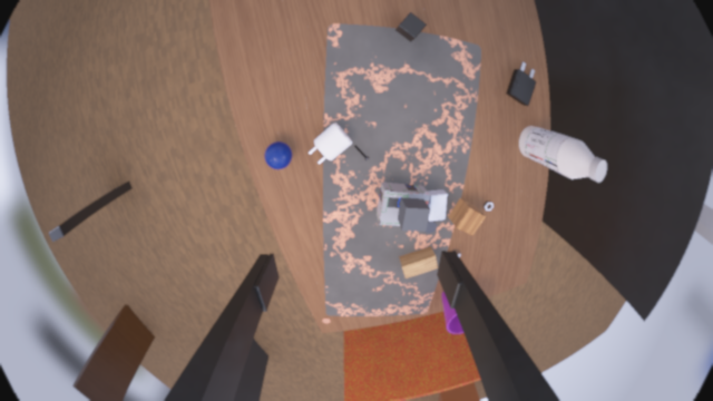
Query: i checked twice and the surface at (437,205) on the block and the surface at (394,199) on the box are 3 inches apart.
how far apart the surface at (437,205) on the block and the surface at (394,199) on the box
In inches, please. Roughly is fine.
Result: 3 inches
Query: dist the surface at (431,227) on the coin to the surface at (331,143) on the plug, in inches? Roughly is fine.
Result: 9 inches
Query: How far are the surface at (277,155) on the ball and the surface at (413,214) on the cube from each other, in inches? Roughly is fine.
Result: 8 inches
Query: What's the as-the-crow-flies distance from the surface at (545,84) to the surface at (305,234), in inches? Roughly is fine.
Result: 20 inches
